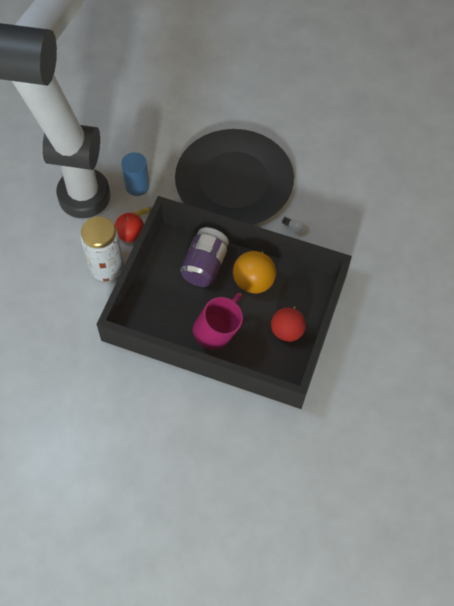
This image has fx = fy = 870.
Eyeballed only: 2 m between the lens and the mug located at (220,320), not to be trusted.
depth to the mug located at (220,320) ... 1.63 m
